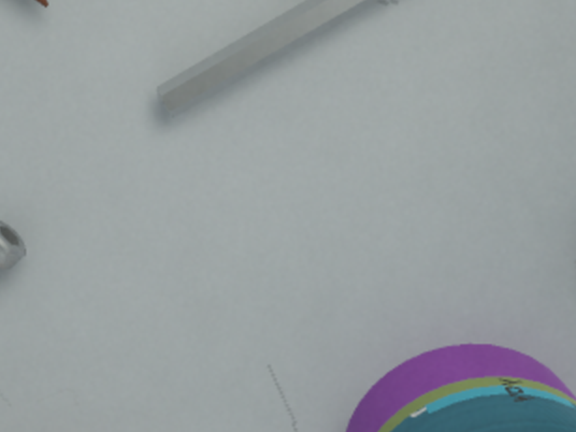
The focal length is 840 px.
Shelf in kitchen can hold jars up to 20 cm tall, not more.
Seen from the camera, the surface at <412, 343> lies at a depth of 17.1 cm.
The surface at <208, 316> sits 16.6 cm from the camera.
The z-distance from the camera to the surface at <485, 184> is 16.3 cm.
